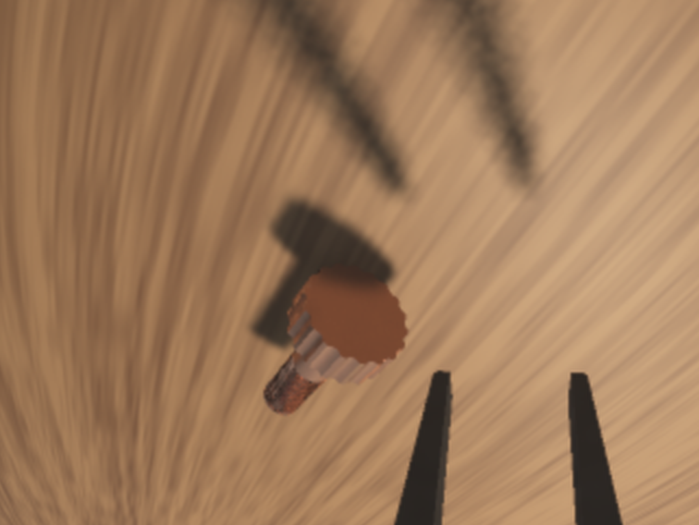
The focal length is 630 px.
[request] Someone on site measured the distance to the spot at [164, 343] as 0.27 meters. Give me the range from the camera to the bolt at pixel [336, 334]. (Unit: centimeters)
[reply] 19.2
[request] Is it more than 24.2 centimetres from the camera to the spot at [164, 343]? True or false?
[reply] true
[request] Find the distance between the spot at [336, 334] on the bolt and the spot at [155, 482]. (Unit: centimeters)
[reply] 28
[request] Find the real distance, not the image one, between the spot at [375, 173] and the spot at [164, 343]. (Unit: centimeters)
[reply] 14
